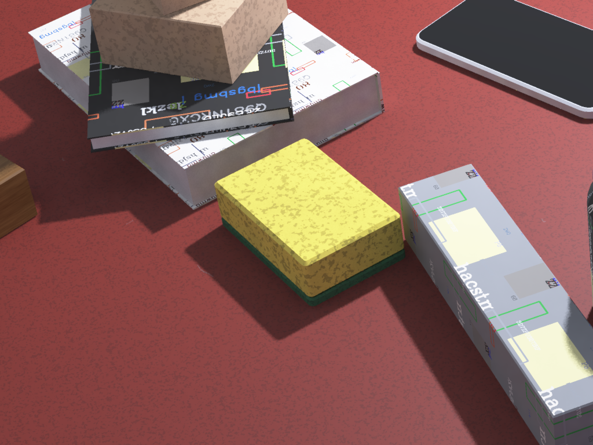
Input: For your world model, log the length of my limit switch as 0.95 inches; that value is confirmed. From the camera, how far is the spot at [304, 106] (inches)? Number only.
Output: 44.1
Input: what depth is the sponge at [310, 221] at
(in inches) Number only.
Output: 40.6
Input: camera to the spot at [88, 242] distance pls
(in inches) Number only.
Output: 43.2
